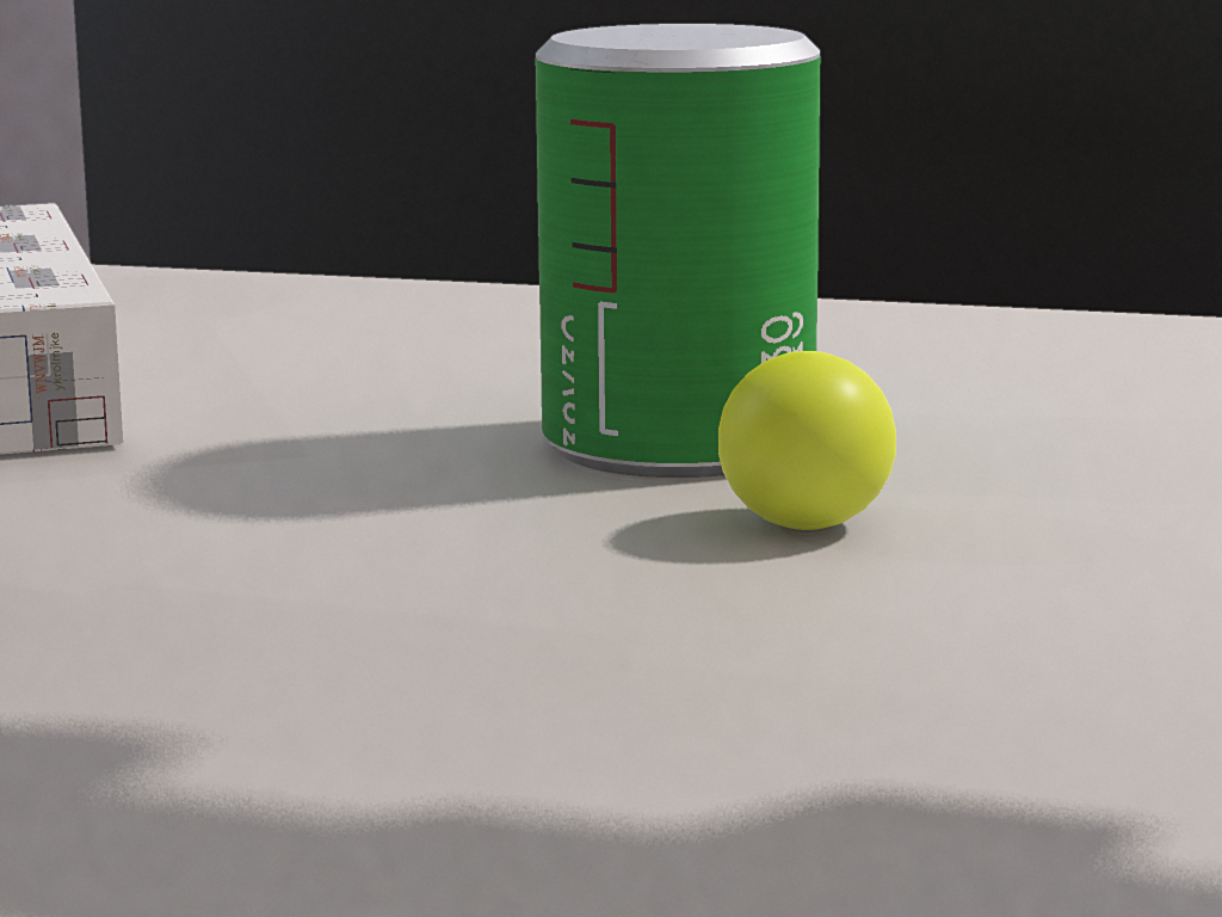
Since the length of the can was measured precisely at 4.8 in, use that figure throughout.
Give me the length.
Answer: 4.8 in
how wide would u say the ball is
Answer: 1.7 in
